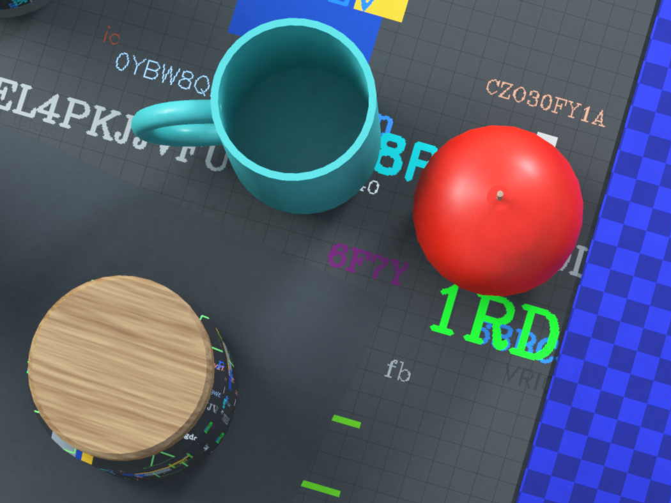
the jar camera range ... 41.1 inches.
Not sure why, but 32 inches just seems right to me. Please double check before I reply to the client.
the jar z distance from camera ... 41.1 inches.
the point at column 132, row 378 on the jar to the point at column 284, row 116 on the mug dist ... 6.6 inches.
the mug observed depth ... 45.6 inches.
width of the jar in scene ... 3.1 inches.
